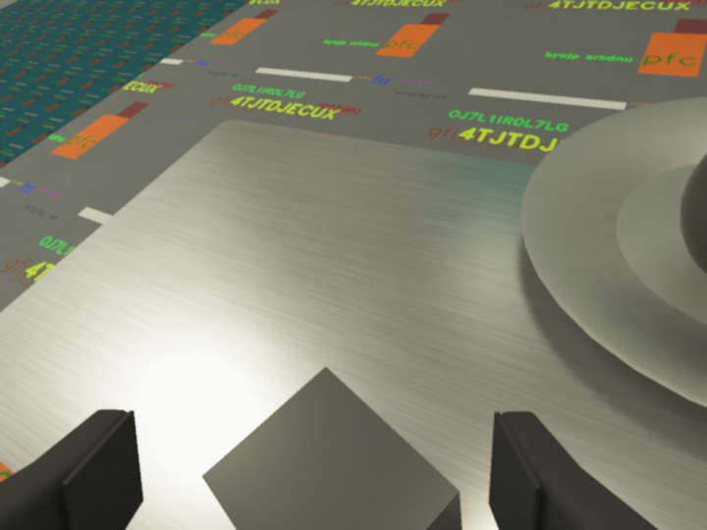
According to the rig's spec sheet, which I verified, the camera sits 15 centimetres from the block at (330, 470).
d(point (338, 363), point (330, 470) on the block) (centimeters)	7.9
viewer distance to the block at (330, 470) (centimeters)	15
